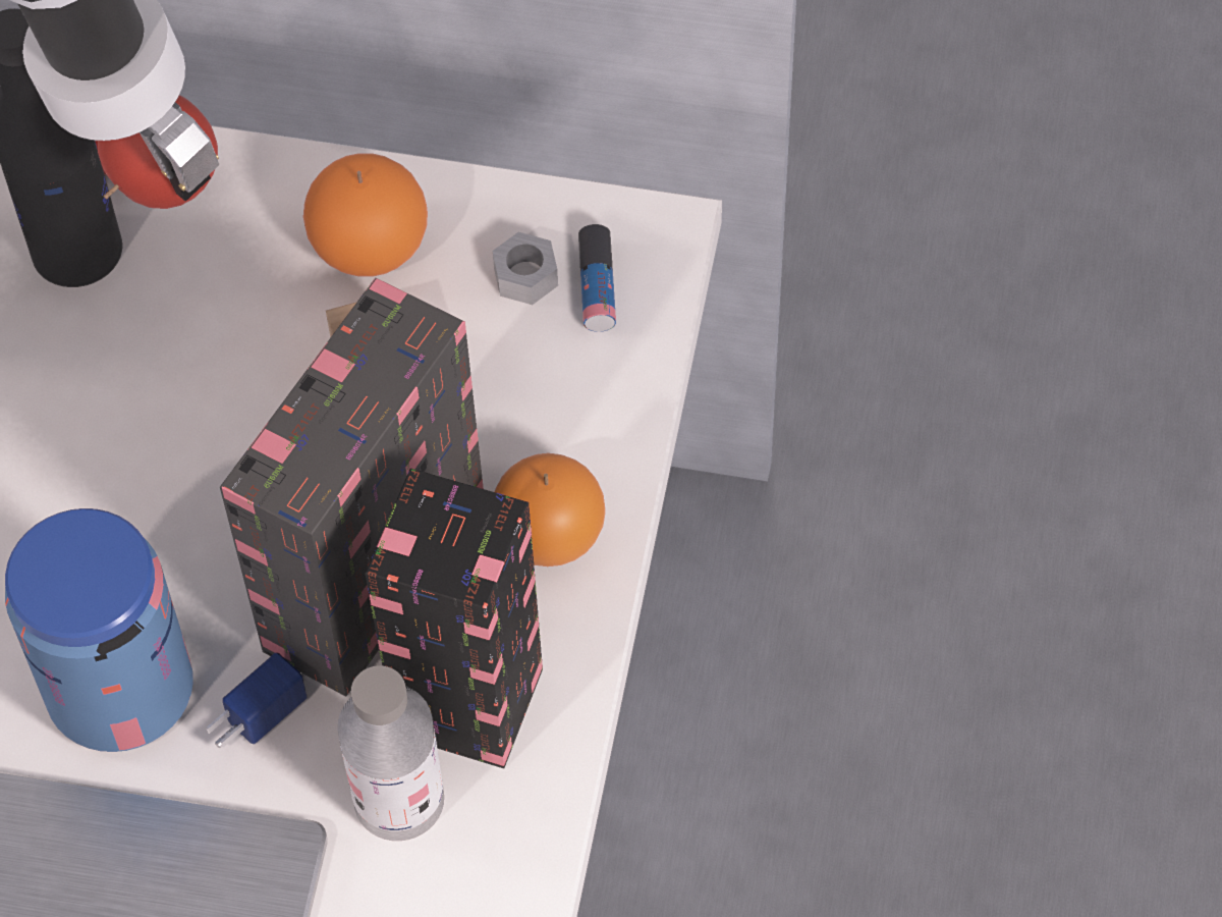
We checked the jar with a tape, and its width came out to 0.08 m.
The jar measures 0.08 m across.
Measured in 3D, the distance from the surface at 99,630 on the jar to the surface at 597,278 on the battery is 0.4 m.
